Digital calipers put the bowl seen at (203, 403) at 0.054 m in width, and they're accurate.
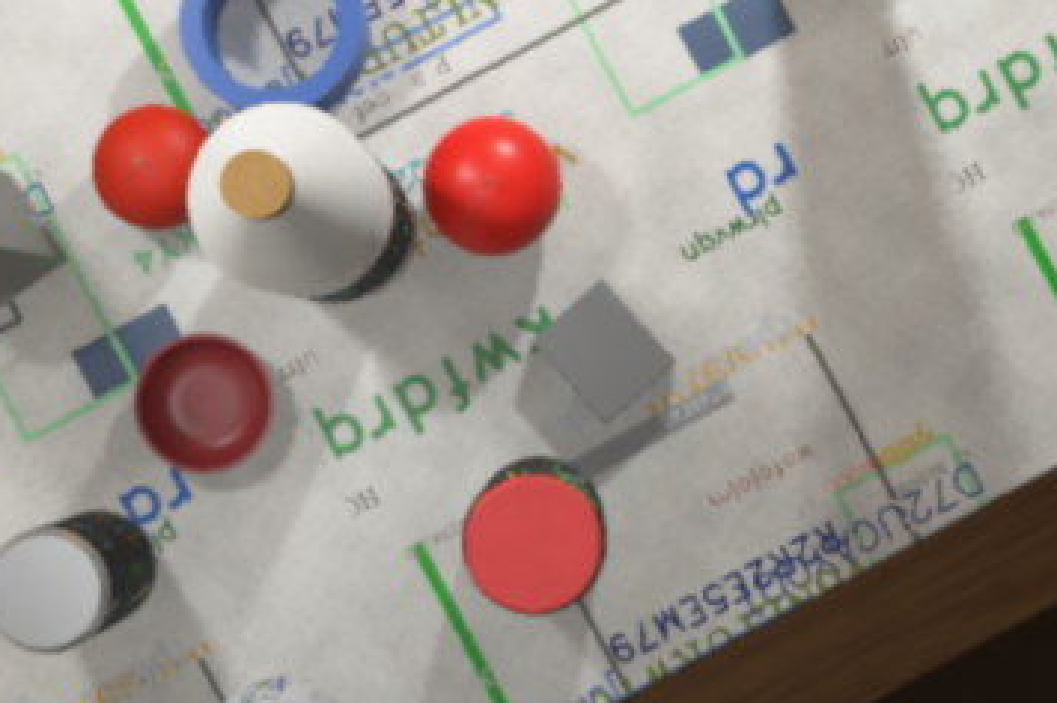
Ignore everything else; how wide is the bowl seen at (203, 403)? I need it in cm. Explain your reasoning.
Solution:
True span ≈ 5.4 cm (as stated)
Answer: 5.4 cm
